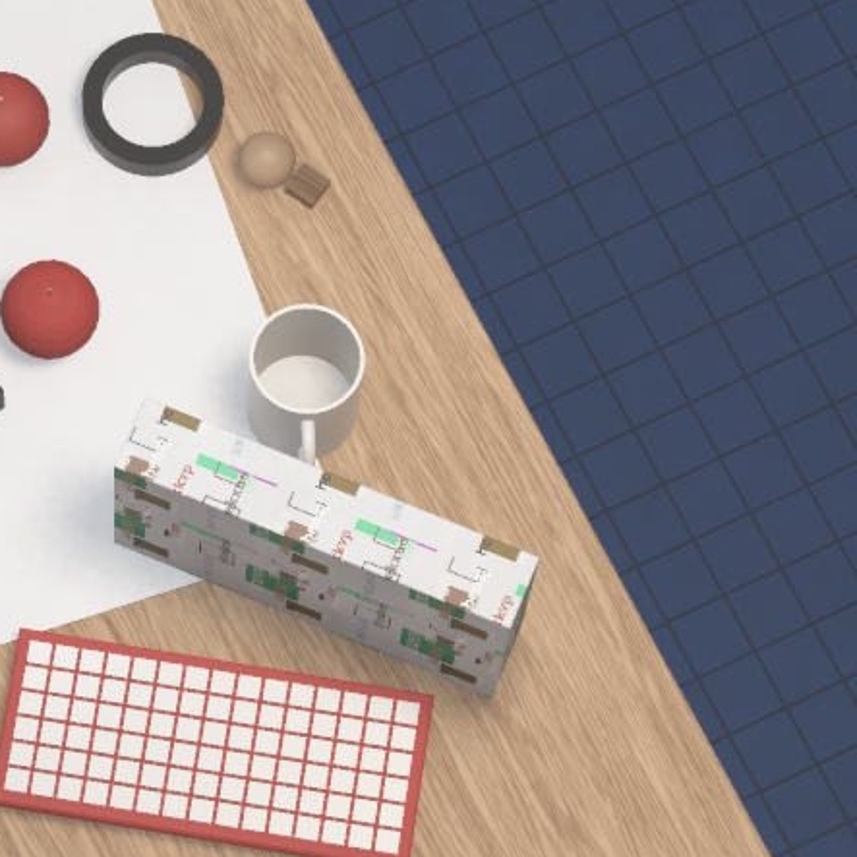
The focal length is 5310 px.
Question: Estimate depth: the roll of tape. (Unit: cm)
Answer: 396 cm

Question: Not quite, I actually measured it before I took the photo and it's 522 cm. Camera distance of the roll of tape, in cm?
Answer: 522 cm

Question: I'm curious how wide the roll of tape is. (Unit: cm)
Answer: 14 cm

